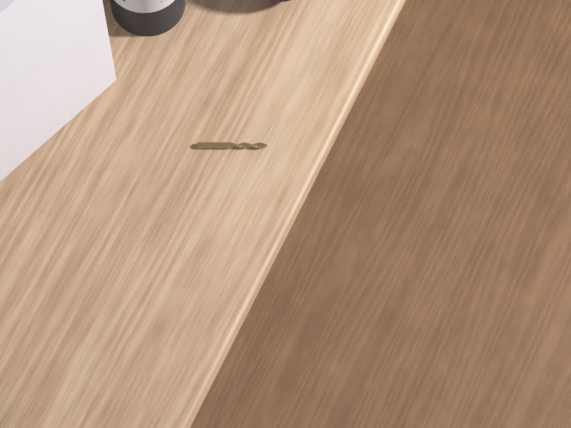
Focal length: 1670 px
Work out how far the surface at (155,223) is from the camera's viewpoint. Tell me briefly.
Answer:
The surface at (155,223) sits about 1.274 m away.
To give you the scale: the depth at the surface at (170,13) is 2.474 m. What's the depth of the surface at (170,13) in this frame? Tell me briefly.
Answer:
It's 2.474 m away.
